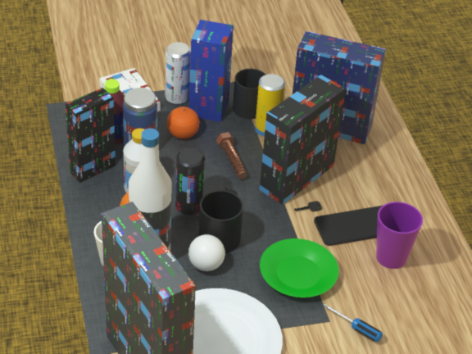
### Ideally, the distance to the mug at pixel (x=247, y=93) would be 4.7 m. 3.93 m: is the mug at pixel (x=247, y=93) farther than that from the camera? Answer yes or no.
No

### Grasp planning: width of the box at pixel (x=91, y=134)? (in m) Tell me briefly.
Edge to edge, the box at pixel (x=91, y=134) spans 0.1 m.

